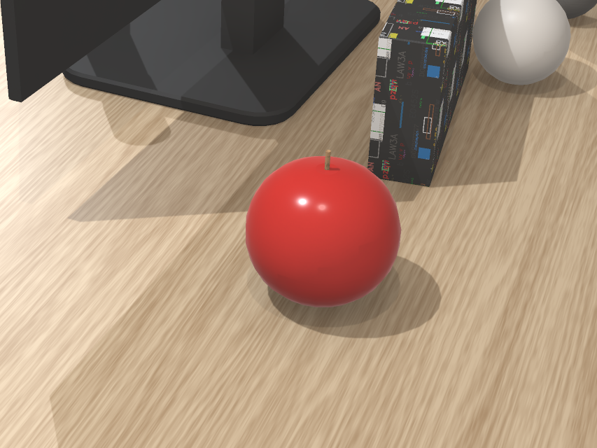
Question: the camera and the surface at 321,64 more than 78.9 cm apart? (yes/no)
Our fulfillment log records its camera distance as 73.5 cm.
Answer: no

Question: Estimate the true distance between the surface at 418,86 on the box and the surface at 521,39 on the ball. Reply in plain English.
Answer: Straight line: 12.3 cm.

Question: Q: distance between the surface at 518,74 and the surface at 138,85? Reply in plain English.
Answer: It comes to 21.6 cm.

